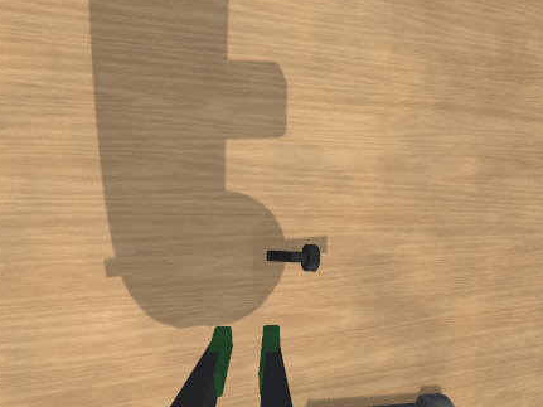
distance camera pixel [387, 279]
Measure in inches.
10.1
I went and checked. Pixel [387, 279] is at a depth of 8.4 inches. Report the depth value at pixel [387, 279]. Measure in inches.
8.4
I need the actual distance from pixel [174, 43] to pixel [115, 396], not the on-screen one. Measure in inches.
7.5
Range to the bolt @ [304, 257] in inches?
7.4
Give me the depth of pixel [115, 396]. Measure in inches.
7.2
